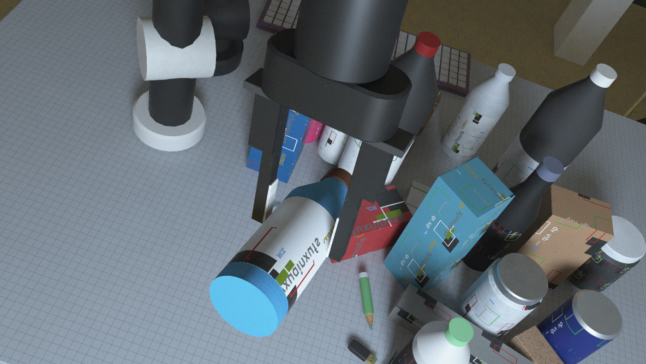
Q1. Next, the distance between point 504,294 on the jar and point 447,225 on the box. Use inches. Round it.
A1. 5

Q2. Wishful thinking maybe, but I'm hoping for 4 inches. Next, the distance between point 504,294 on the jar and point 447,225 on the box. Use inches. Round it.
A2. 5

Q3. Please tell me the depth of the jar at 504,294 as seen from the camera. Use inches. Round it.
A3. 32

